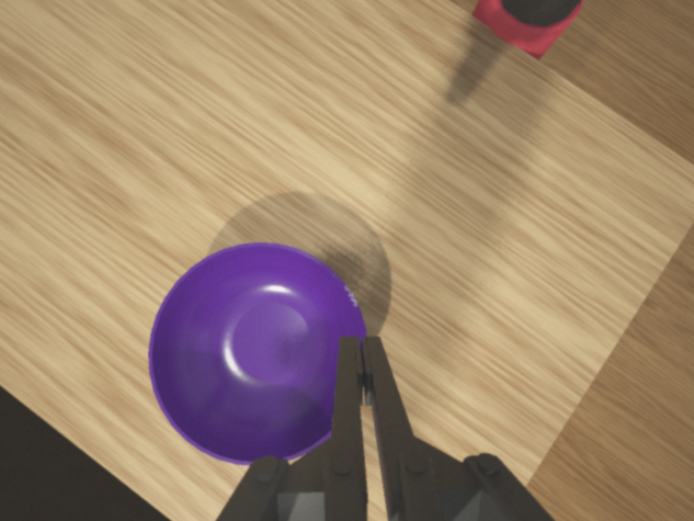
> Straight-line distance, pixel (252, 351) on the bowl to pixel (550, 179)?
31.6 centimeters
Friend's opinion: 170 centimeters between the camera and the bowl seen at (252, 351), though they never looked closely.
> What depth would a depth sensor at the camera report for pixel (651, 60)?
130.2 centimeters
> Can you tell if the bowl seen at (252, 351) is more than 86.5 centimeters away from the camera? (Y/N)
N
